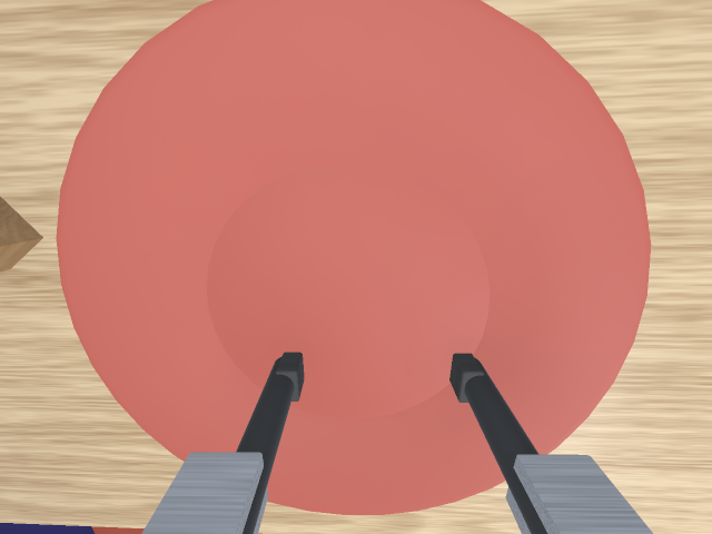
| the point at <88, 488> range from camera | 20.5 cm |
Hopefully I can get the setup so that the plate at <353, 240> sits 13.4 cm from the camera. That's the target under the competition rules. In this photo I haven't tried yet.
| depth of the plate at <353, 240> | 12.9 cm |
